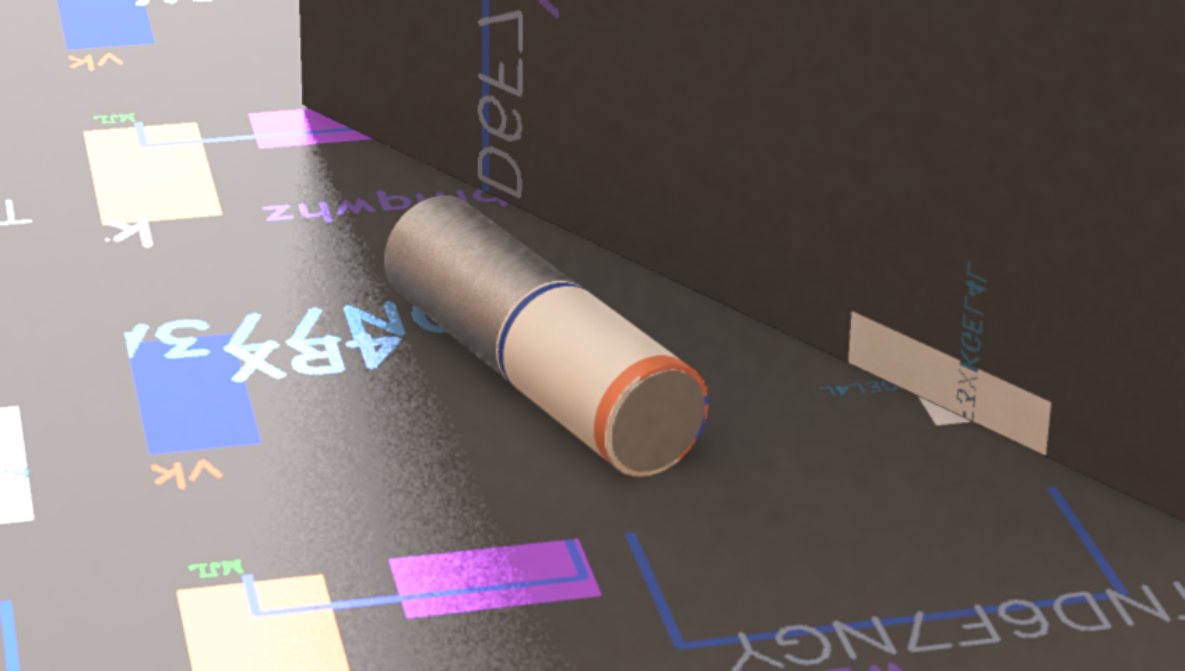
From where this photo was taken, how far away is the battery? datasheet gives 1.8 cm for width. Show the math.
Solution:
Physical size: about 1.8 cm (your figure)
Edge pixels: (509, 381), (580, 287)
Size in the image = sqrt((580 - 509)^2 + (381 - 287)^2) = 118 px
Focal length: about 3100 px
Depth = focal length * physical size / size in the image = 3100 * 1.8 / 118 = 47.3 cm
